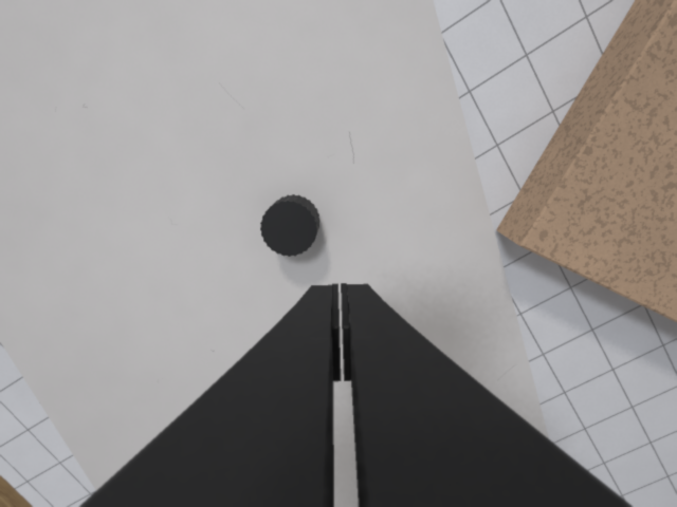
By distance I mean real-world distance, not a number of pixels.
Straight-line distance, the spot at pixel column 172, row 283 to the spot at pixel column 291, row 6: 12.3 cm.
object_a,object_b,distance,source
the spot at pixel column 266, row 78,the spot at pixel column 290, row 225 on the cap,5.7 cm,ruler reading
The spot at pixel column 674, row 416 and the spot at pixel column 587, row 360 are 5.4 cm apart.
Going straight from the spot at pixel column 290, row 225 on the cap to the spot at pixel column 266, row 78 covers 5.7 cm.
